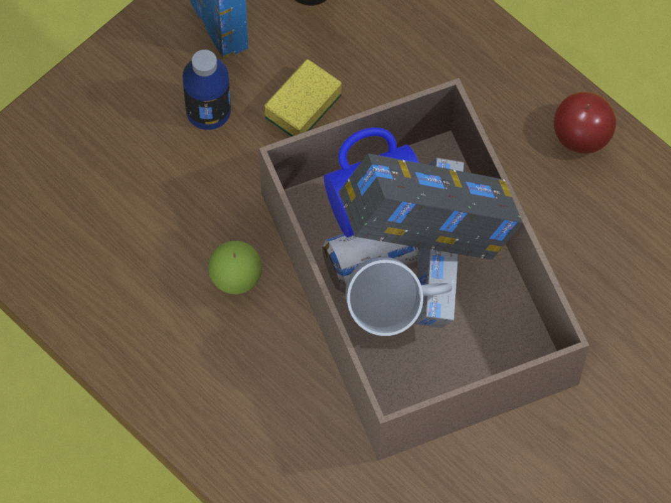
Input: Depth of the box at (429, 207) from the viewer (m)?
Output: 2.71 m
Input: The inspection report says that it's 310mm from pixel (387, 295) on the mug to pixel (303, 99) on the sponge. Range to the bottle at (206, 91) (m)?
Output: 2.93 m
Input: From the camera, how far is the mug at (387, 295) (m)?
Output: 2.83 m
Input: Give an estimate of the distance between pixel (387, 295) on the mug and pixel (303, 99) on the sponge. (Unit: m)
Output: 0.31 m
